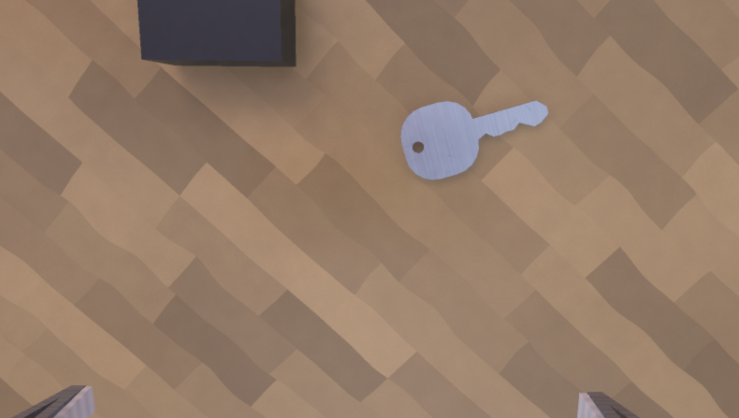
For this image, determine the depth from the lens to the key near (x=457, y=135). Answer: 6.8 in
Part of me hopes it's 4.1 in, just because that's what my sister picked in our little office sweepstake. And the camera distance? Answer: 6.8 in
